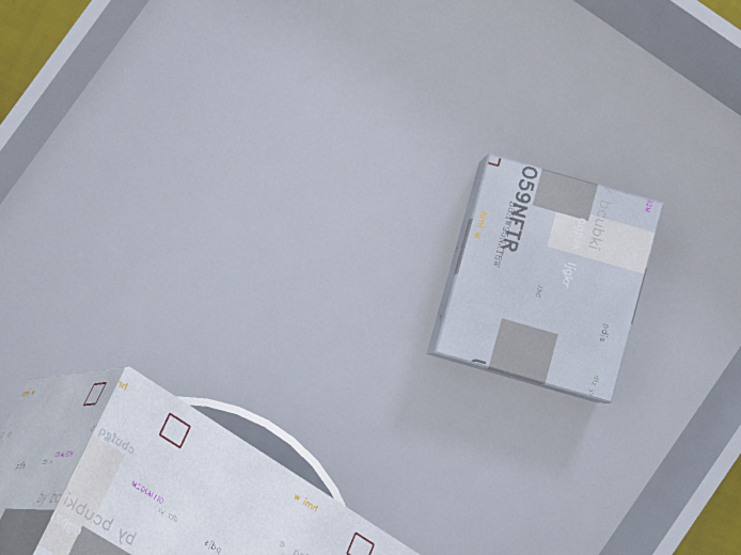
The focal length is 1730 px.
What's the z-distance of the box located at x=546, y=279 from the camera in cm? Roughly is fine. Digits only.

70

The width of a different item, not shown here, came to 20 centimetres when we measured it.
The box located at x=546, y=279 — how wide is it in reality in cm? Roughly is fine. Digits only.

8

